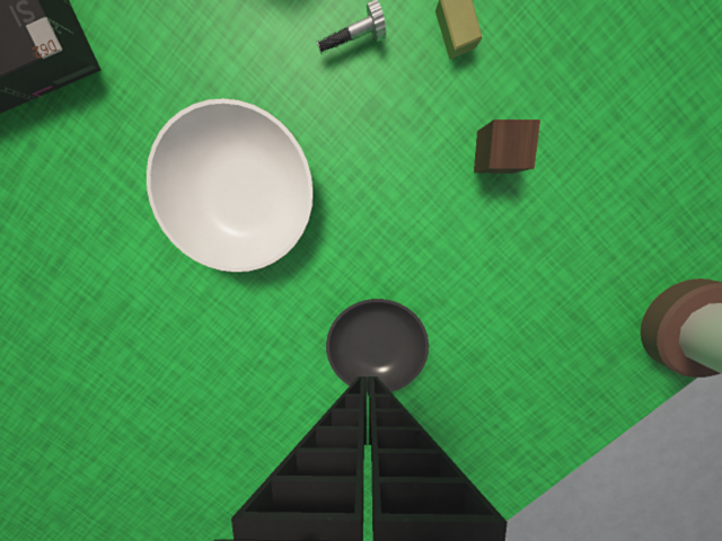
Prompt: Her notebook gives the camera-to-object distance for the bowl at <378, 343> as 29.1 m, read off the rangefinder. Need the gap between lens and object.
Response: I think there's been a mix-up: it looks like 29.1 cm, not 29.1 m.

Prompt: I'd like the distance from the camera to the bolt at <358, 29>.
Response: Maybe 22.5 cm.

